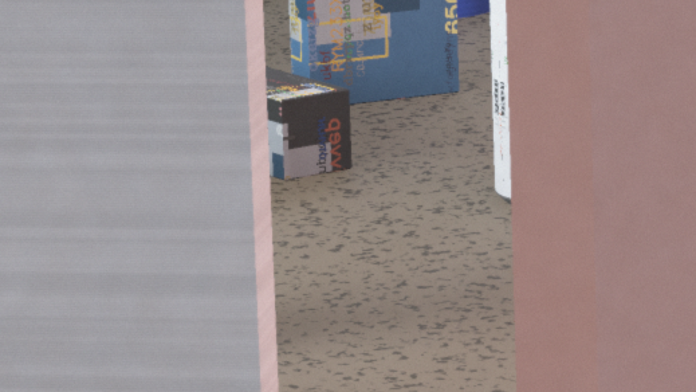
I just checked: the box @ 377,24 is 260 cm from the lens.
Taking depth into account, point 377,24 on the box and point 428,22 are 3.4 cm apart.
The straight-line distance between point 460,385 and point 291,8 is 66.4 cm.
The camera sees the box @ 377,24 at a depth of 260 cm.
